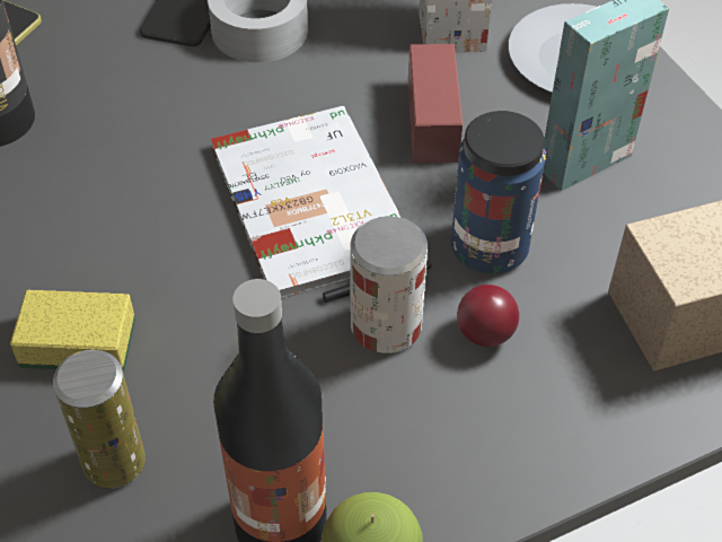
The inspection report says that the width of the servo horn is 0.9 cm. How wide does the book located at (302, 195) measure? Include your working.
Depth ≈ 118.2 cm
Endpoints: (243, 223), (376, 170)
Span in pixels = √((376 − 243)² + (223 − 170)²) = 143 px
Focal length ≈ 1180 px
Real span = depth × span in pixels / focal length = 118.2 × 143 / 1180 = 14.3 cm
